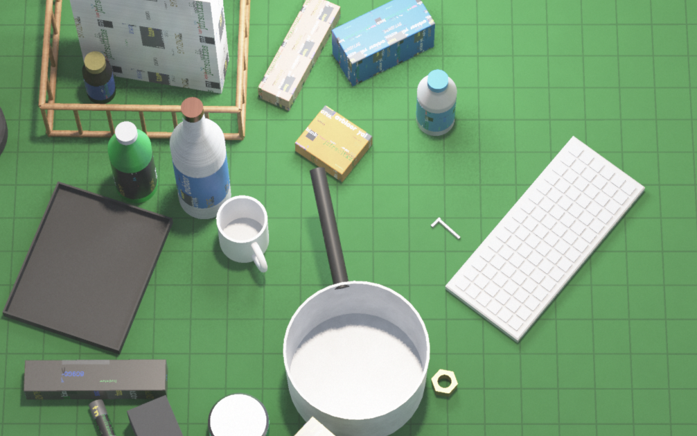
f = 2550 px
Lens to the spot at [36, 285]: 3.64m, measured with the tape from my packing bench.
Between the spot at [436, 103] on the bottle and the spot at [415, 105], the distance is 0.11m.
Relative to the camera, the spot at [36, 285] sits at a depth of 3.64m.
